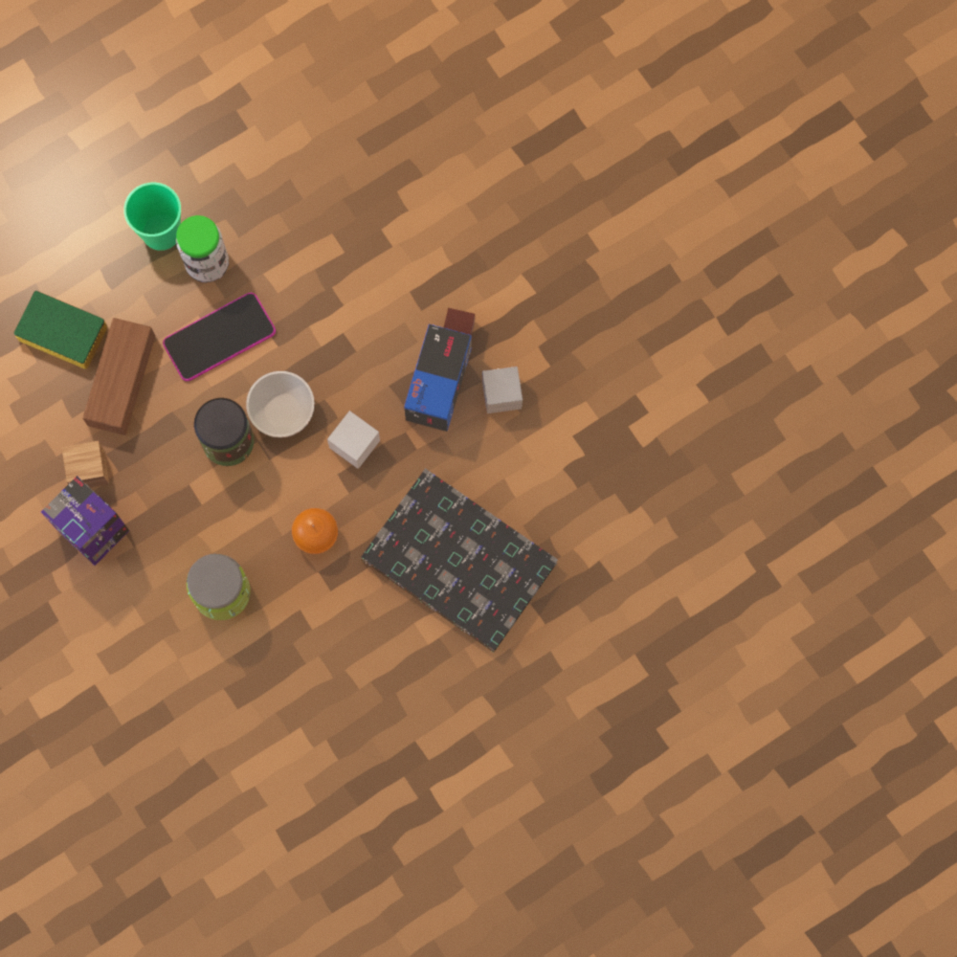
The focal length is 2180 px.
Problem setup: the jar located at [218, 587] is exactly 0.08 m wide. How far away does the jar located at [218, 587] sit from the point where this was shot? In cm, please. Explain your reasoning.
Actual span ~ 8.0 cm (your figure)
Endpoints: (191, 600), (244, 573)
Span in the image = sqrt((244 - 191)**2 + (600 - 573)**2) = 59 px
Depth = focal length * actual span / span in the image = 2180 * 8.0 / 59 = 295.6 cm
